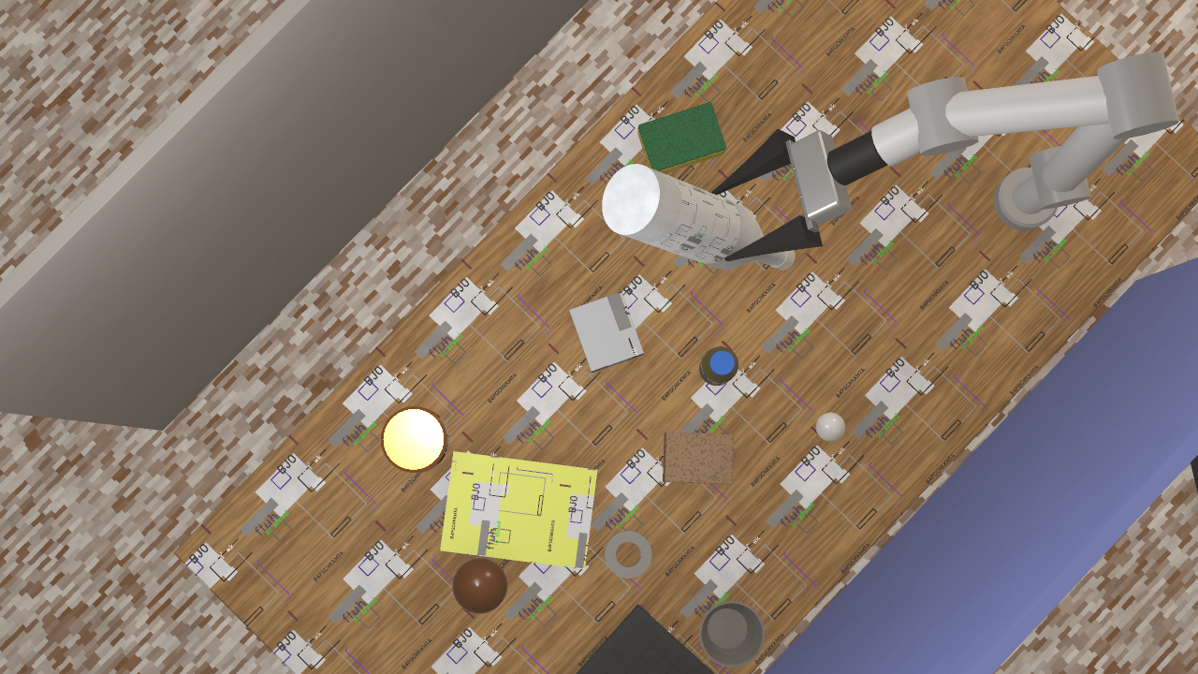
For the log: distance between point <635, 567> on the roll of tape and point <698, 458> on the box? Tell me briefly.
It comes to 0.6 feet.
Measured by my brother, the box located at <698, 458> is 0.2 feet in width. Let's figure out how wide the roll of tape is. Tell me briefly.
0.2 feet wide.
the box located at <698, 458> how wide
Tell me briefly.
0.2 feet
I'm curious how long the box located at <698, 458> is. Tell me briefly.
0.3 feet end to end.
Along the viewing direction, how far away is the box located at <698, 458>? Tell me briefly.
The camera is 6.7 feet from the box located at <698, 458>.
